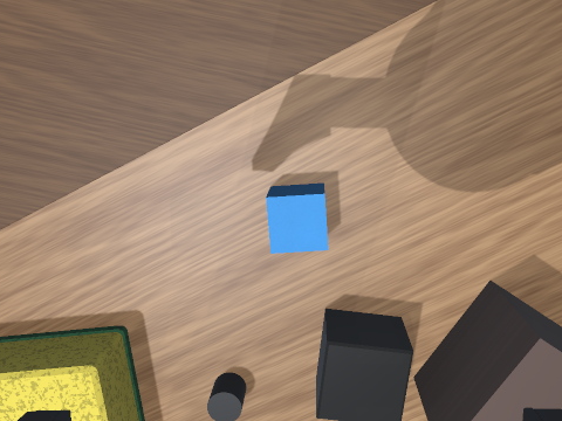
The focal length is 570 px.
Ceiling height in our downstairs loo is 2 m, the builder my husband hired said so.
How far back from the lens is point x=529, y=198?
Close to 0.241 m.

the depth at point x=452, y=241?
0.248 m.

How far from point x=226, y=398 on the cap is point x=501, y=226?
I'd say 0.142 m.

